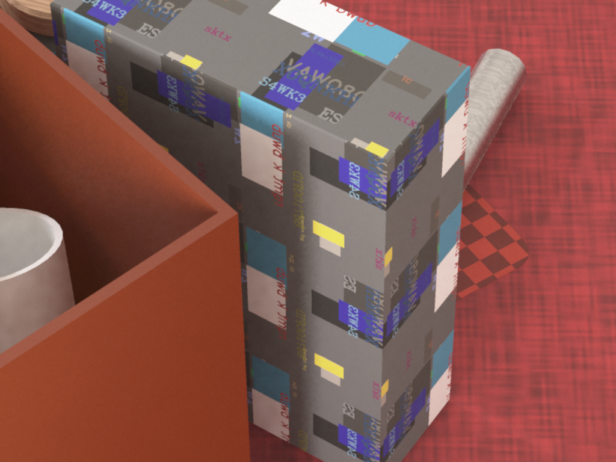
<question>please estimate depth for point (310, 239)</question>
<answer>Approximately 91.2 centimeters.</answer>
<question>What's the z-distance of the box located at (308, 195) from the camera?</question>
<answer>Approximately 89.2 centimeters.</answer>
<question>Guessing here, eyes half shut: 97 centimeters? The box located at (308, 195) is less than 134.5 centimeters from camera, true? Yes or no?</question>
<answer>Yes.</answer>
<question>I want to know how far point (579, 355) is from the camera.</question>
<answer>Approximately 106.5 centimeters.</answer>
